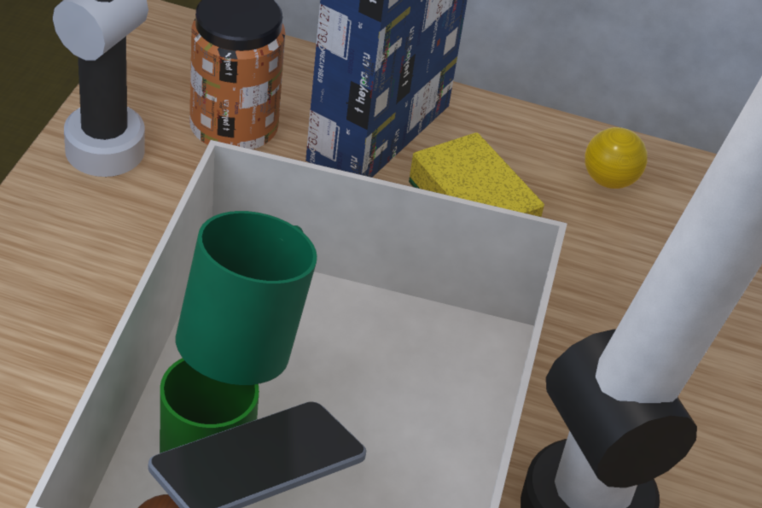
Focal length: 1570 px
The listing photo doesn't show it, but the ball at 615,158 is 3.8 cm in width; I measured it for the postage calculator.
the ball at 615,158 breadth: 3.8 cm
